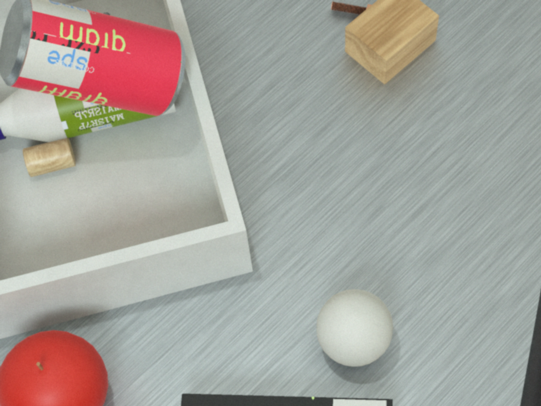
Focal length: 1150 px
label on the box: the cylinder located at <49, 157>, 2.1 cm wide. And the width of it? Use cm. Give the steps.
Real size ~ 2.1 cm (given)
No estimate is needed, so the answer is 2.1 cm.
